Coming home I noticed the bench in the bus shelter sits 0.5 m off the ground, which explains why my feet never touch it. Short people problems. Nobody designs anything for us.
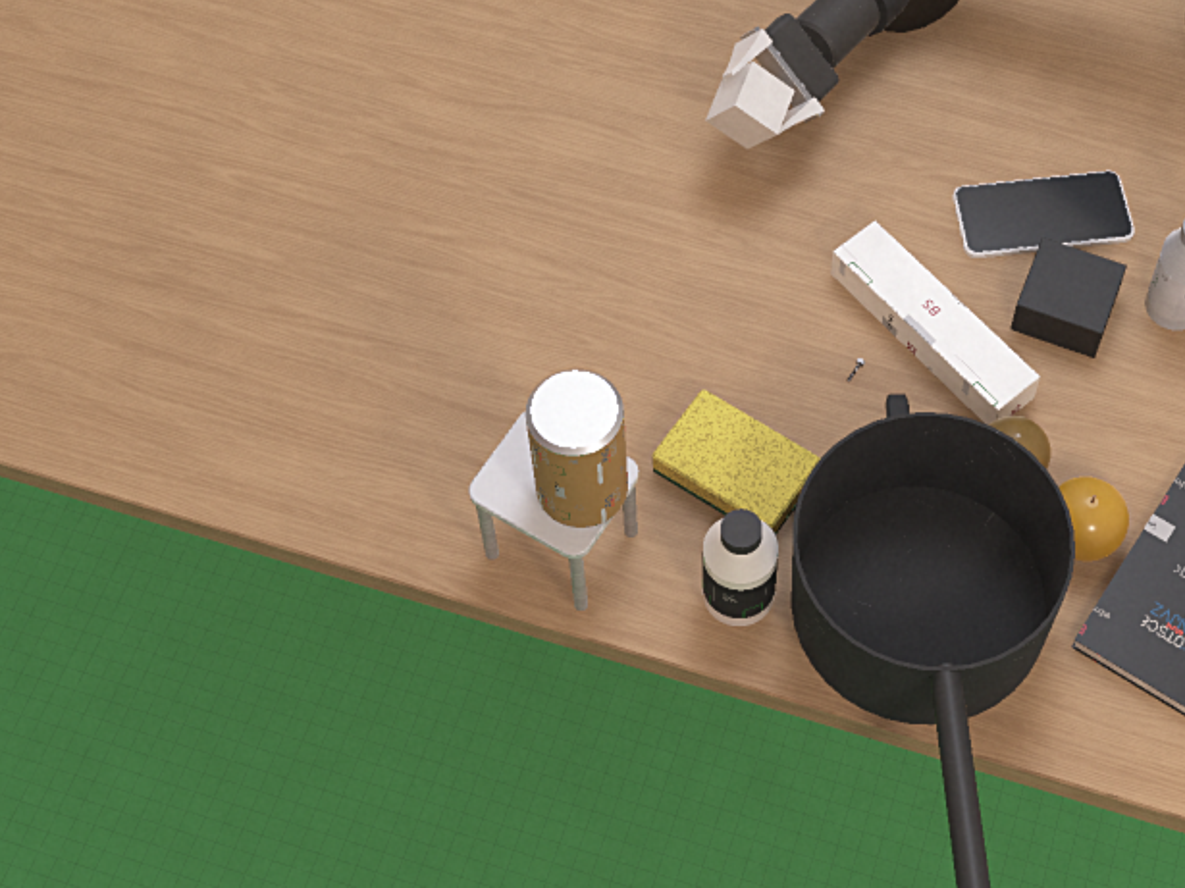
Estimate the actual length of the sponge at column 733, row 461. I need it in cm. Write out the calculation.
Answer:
Depth ≈ 166.0 cm
Edges: (673, 427), (796, 500)
Apparent size = sqrt((796 - 673)^2 + (500 - 427)^2) = 143 px
Focal length ≈ 2170 px
Real size = depth * apparent size / focal length = 166.0 * 143 / 2170 = 10.9 cm
